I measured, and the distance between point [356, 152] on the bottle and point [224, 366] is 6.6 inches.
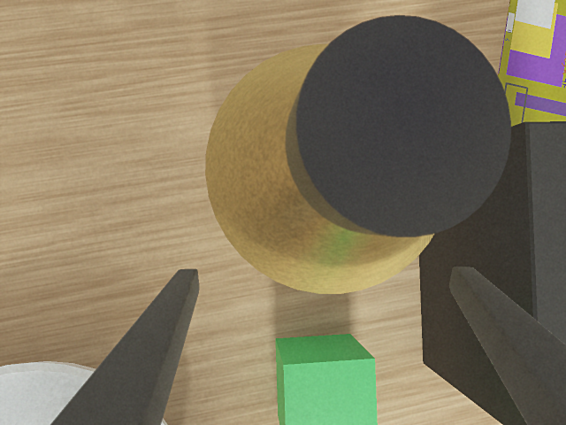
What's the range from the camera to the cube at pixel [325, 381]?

That's 6.5 inches.

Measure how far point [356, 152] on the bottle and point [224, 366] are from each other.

I'll go with the given 6.6 inches.

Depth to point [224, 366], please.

It's 7.8 inches away.

